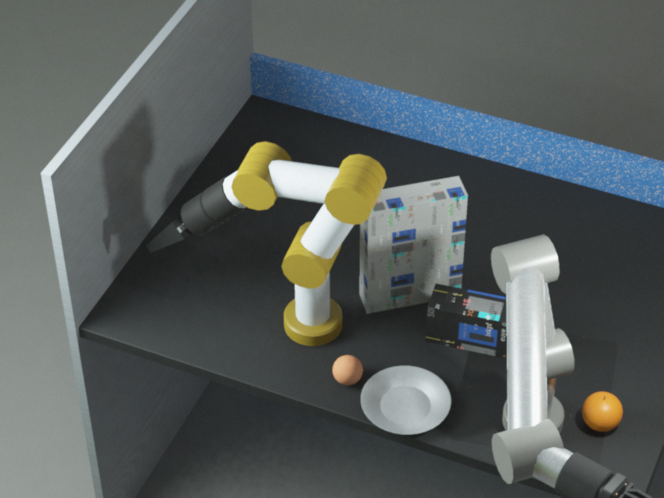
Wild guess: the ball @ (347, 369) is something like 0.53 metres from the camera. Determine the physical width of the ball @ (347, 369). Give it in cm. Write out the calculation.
Distance ≈ 314.3 cm
Opposite edges: (332, 370), (362, 370)
Apparent span = 362 − 332 = 30 px
Focal length ≈ 1670 px
Real span = distance × apparent span / focal length = 314.3 × 30 / 1670 = 5.6 cm
